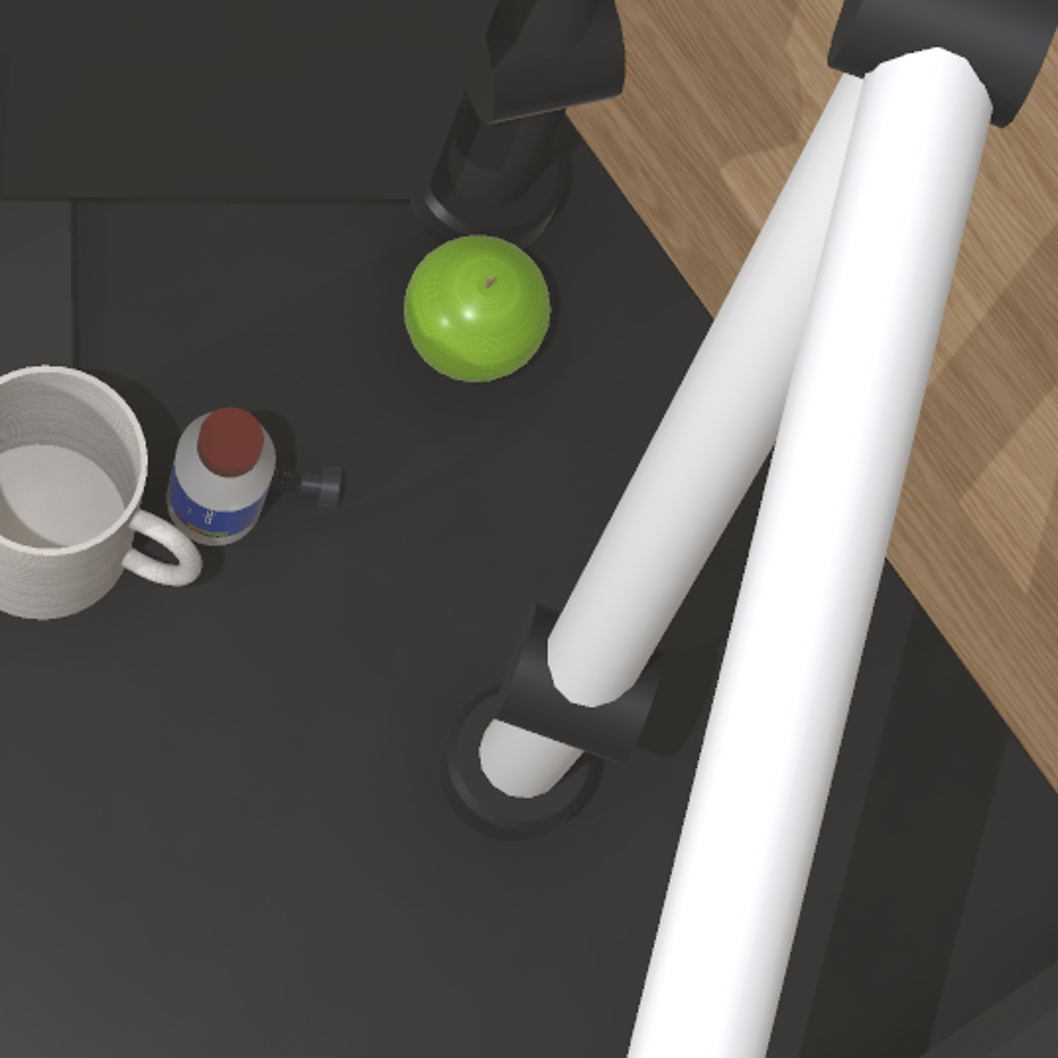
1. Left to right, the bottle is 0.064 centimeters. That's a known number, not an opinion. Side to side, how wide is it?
Roughly 4 centimeters. The 0.064 centimeters figure must have the wrong number or unit.
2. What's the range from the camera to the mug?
Around 168 centimeters.
